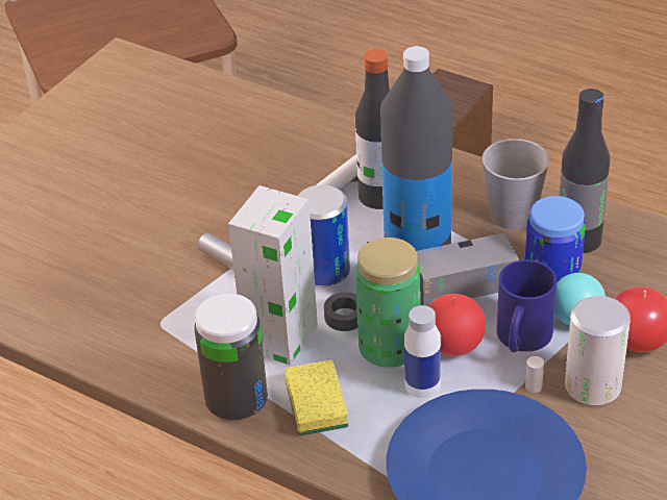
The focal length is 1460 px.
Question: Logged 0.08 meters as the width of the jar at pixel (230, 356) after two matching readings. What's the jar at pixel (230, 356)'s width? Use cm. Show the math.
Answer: Physical size = 8.0 cm (your figure)
There's nothing to calculate: the width is 8.0 cm.
